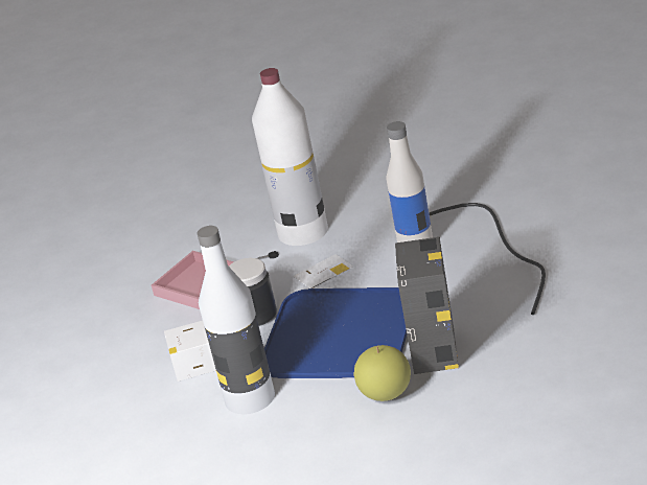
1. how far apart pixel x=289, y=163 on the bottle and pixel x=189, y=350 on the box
Around 38 cm
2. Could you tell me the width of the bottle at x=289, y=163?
Around 8 cm
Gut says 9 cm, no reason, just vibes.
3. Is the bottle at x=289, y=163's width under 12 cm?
Yes
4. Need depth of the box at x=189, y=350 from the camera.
Around 239 cm
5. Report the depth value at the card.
Around 261 cm
